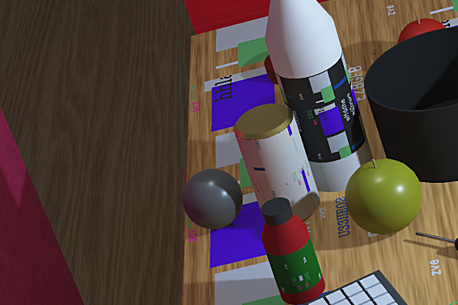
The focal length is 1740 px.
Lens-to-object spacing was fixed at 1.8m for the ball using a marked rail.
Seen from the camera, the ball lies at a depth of 1.8m.
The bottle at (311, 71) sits 1.8m from the camera.
